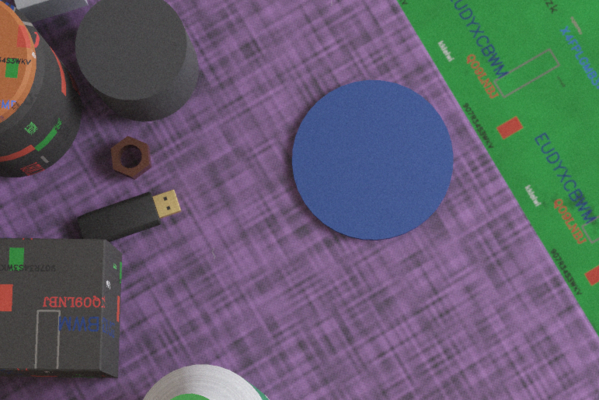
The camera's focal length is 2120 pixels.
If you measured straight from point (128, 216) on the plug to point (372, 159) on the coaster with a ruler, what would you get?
5.2 inches
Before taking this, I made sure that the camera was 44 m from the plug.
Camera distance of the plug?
That 44 m doesn't fit this picture. I'd estimate 43.8 inches.
